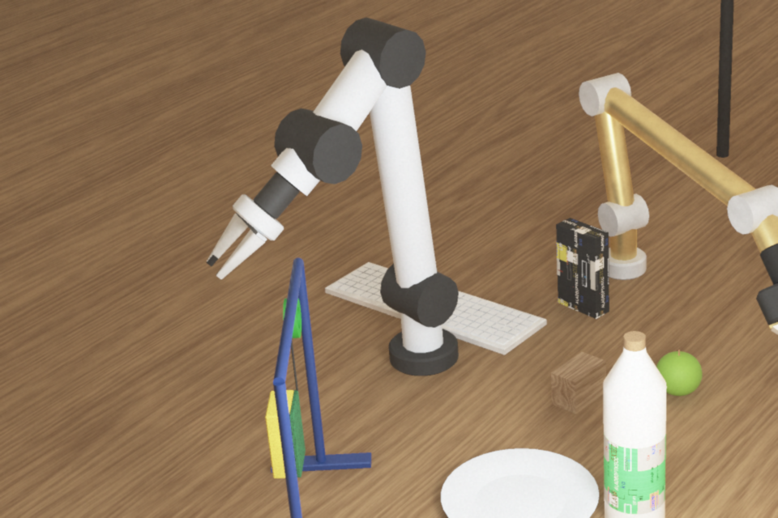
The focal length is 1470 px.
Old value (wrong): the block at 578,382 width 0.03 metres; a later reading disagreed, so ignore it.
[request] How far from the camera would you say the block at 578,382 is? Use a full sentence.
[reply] The block at 578,382 has a depth from the camera of 2.41 metres.
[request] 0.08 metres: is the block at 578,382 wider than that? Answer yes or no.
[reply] yes
